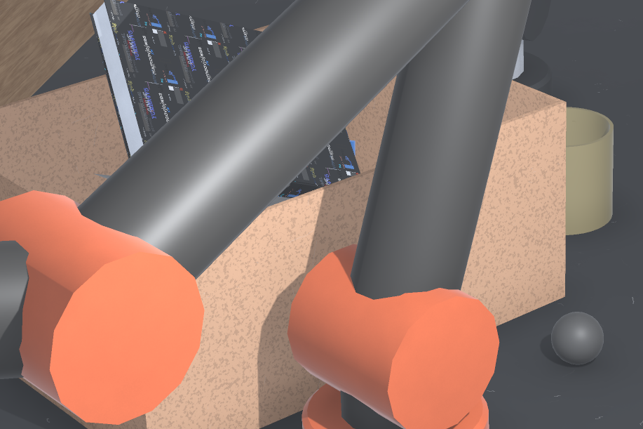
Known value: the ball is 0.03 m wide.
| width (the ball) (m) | 0.03 |
